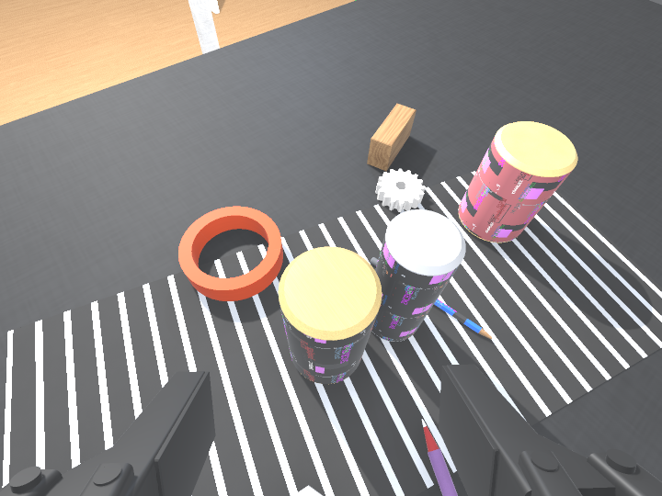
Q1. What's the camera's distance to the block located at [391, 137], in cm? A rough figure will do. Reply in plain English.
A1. Roughly 43 centimeters.

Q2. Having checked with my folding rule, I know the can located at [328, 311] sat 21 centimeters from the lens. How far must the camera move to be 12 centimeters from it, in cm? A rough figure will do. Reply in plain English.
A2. Going by the figure you gave, it's 9 centimeters.

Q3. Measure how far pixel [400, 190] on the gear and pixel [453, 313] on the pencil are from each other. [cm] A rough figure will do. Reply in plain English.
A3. I get 15 centimeters.

